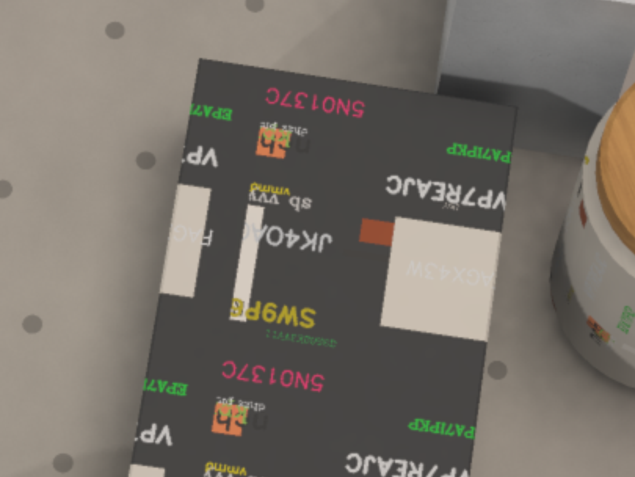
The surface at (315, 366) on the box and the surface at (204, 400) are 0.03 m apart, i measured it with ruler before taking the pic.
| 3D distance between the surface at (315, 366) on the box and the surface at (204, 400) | 0.03 m |
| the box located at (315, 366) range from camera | 0.9 m |
